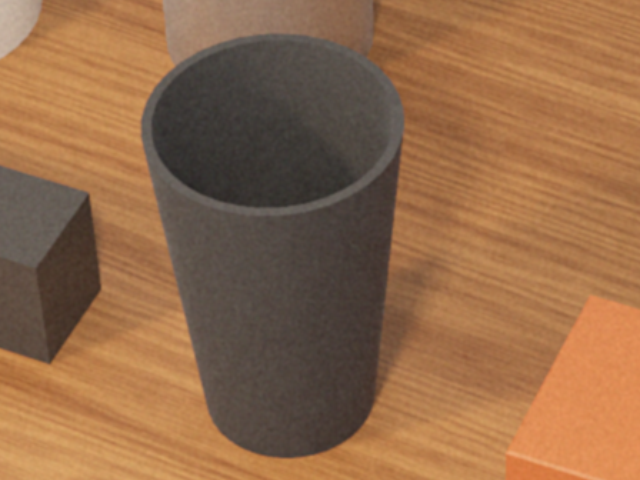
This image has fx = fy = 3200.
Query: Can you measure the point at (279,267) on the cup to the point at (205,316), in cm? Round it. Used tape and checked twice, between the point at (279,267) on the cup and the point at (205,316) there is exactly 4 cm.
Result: 4 cm
